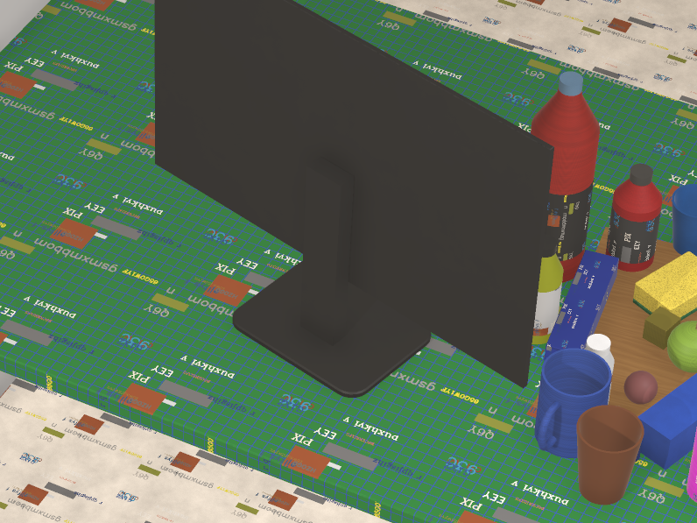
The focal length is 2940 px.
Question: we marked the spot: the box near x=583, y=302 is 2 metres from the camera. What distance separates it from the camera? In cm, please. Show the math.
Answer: Distance = 200.0 cm (as stated)
So the depth is 200.0 cm.
